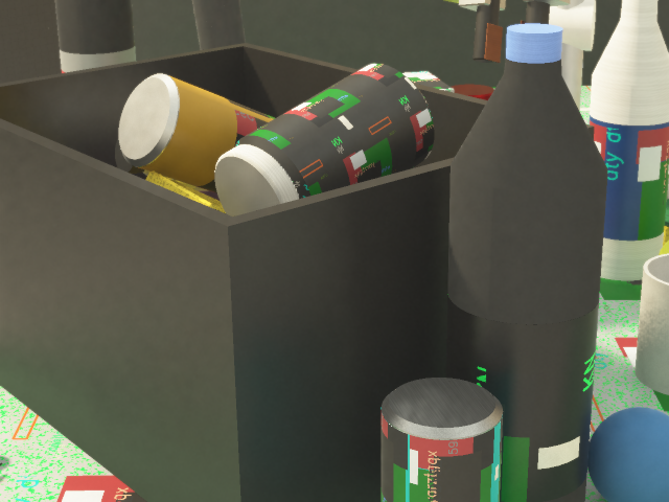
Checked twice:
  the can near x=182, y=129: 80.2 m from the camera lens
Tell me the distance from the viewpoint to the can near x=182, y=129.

80.2 m can't be right. It looks like about 80.2cm.

